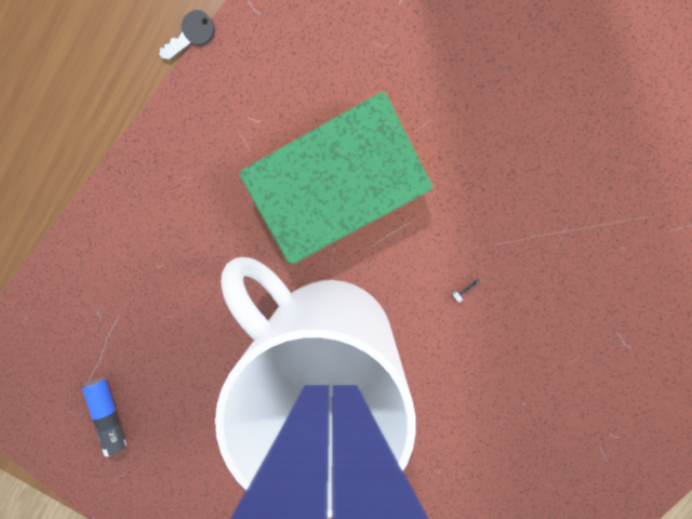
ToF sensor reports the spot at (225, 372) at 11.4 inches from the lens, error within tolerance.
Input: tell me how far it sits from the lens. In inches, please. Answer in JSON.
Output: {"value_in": 11.4}
